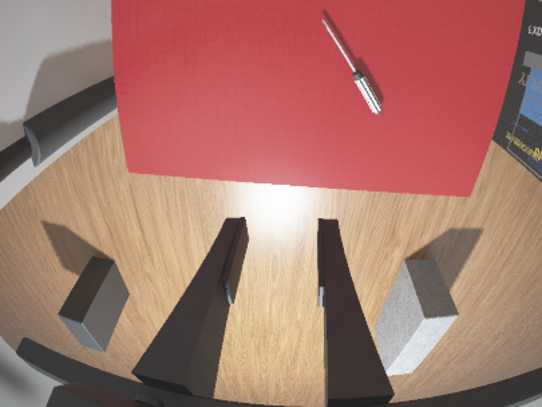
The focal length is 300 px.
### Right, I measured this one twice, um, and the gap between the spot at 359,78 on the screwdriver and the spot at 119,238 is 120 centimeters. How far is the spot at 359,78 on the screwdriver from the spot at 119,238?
I'll go with the given 120 centimeters.

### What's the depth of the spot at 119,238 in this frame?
117.5 centimeters from the camera.

